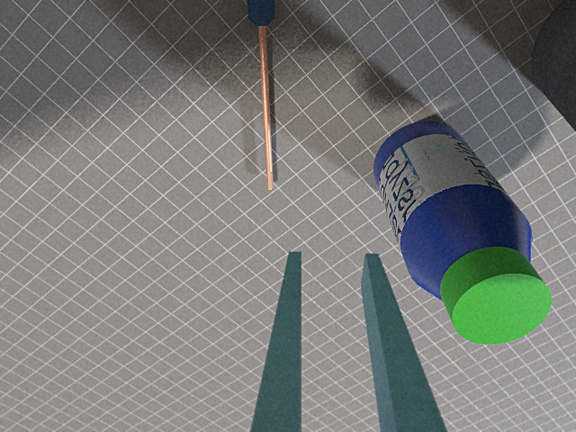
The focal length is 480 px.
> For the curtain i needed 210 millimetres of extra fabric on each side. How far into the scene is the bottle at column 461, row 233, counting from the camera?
around 158 millimetres
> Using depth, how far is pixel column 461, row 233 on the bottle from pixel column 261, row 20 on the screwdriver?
around 107 millimetres
